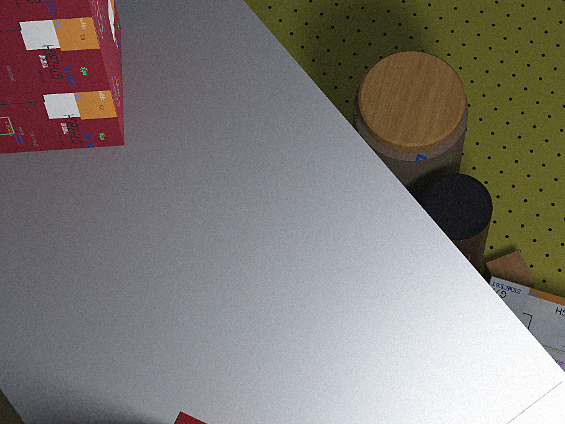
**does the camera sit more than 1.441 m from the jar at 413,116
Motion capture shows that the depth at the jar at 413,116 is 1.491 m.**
yes

